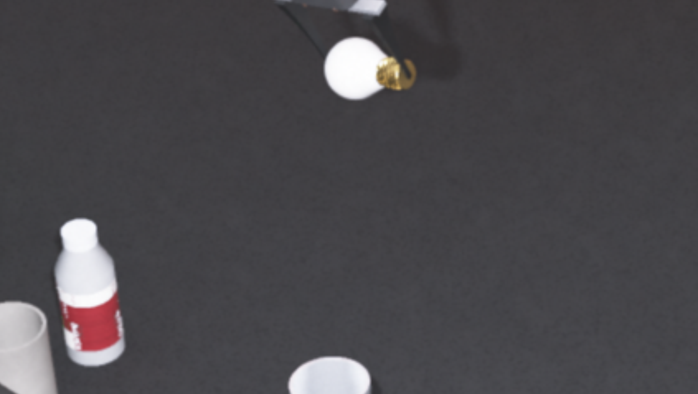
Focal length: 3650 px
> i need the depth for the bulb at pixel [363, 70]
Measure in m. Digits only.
3.12
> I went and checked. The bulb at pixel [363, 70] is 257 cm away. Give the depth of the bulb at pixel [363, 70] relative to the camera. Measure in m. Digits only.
2.57
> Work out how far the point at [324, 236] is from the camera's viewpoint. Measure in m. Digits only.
2.78
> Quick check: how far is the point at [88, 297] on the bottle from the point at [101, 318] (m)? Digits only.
0.02
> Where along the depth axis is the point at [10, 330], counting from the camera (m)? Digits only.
2.62
